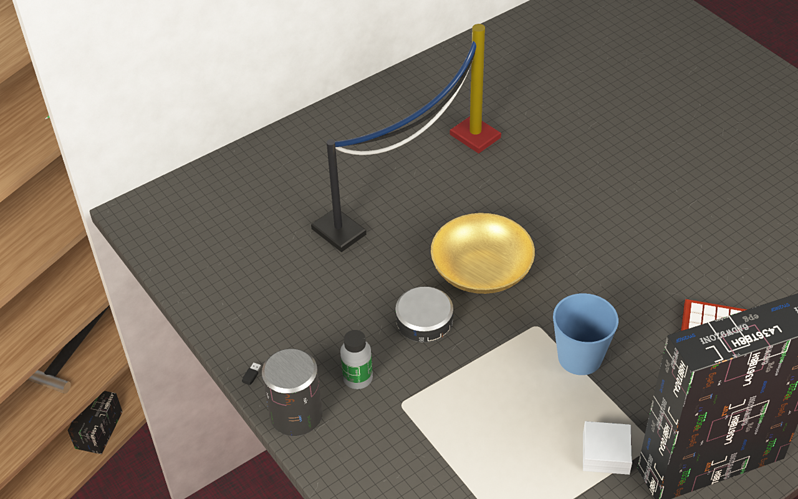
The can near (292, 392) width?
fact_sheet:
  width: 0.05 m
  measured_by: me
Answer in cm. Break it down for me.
Physical span = 5.0 cm (your figure)
No estimate is needed, so the answer is 5.0 cm.
